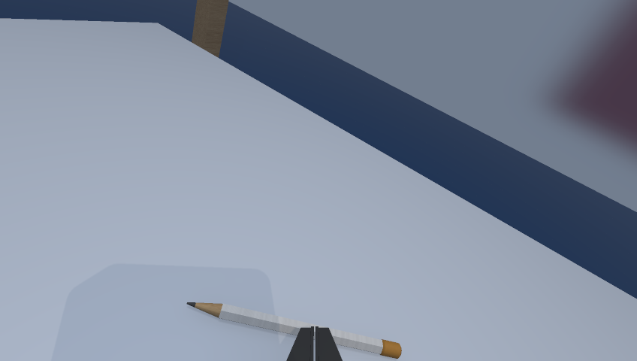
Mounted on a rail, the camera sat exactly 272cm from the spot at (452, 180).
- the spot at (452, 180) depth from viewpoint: 272cm
